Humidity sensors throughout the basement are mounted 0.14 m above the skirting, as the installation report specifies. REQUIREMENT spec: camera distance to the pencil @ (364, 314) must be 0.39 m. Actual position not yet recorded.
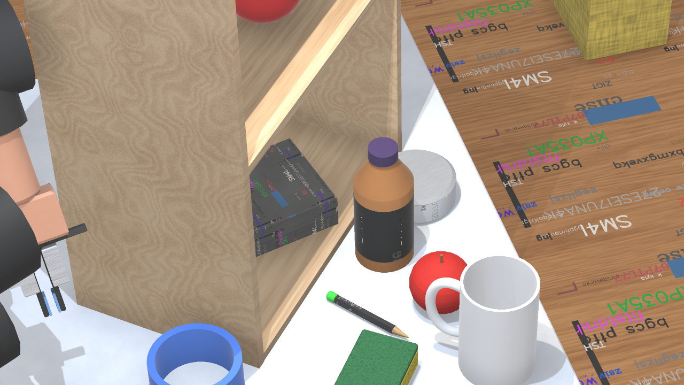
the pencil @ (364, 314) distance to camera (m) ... 1.98
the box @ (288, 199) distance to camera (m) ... 2.04
